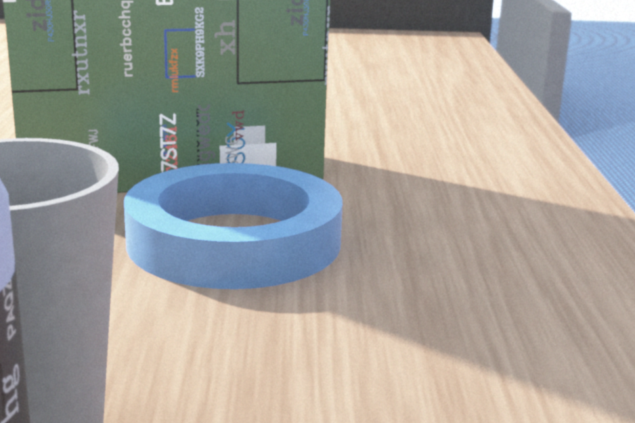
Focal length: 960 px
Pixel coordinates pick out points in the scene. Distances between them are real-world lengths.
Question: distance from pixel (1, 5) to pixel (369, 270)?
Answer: Approximately 27.5 inches

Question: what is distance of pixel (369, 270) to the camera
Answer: Approximately 18.4 inches

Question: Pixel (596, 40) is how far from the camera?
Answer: Approximately 168.2 inches

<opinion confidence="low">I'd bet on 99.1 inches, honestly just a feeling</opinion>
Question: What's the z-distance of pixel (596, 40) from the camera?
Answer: Approximately 168.2 inches

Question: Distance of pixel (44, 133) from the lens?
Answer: Approximately 20.9 inches

